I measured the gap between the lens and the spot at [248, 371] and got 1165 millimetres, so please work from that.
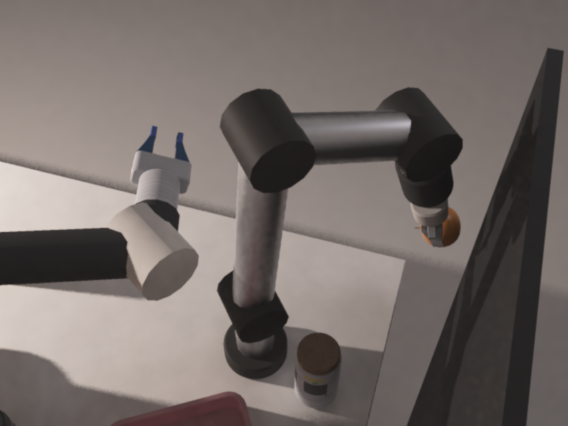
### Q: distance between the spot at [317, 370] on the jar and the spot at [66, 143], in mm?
1942

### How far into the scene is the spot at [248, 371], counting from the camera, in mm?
1165

